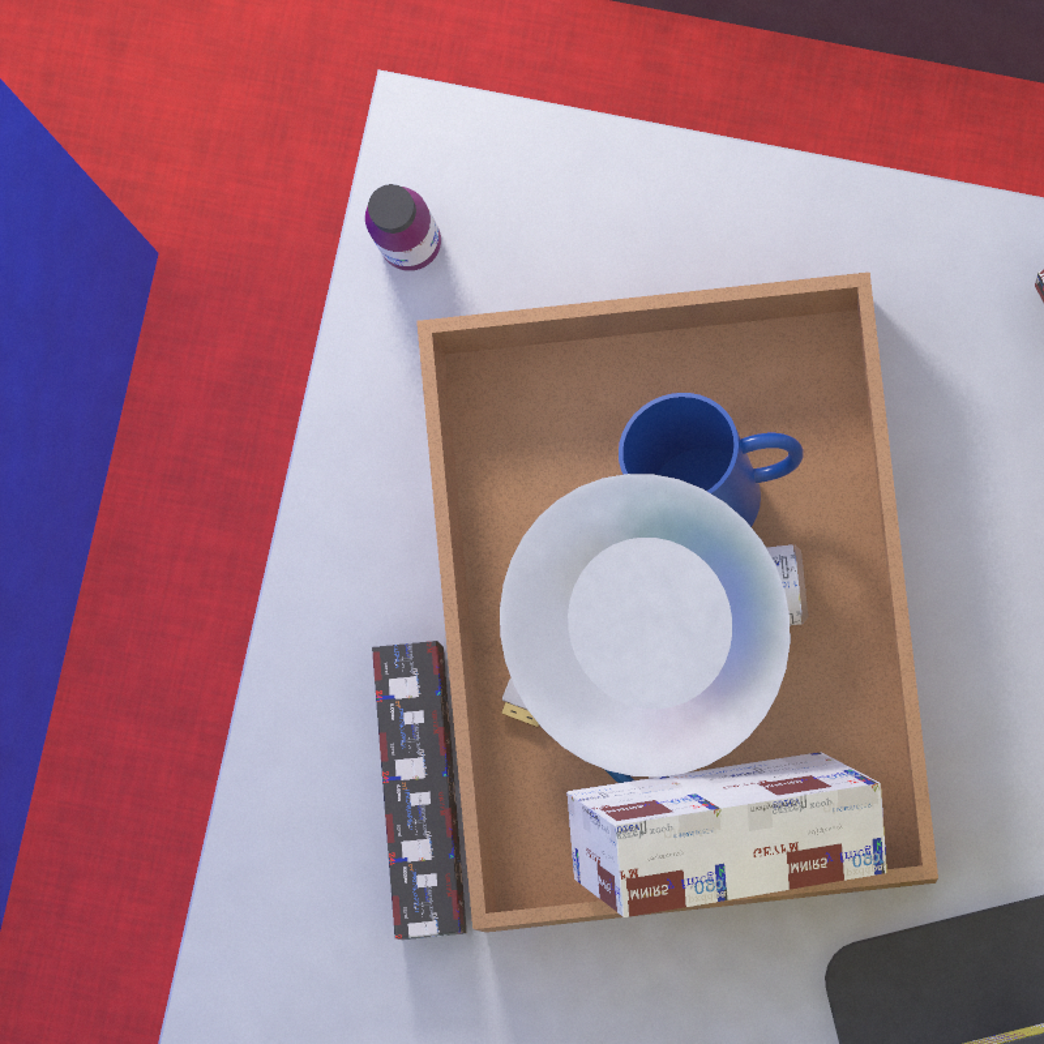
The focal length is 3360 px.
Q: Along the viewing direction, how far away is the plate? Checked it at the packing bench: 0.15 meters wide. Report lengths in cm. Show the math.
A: Actual span: about 15.0 cm (from the question)
Edges: (500, 625), (788, 625)
Span in pixels = 788 - 500 = 288 px
Distance = focal length * actual span / span in pixels = 3360 * 15.0 / 288 = 175.0 cm
